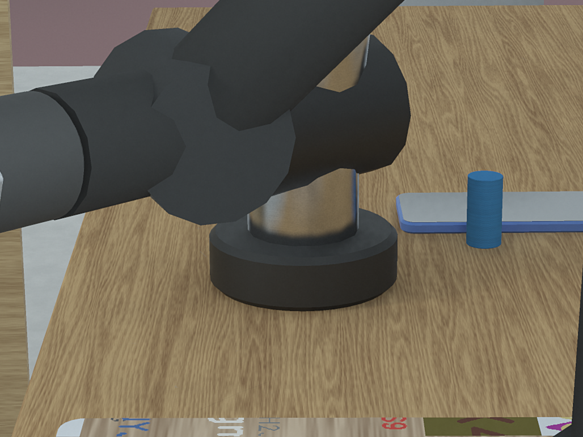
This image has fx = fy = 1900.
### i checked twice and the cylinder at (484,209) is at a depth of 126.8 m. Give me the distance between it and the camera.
Roughly 126.8cm. The 126.8 m figure must have the wrong number or unit.

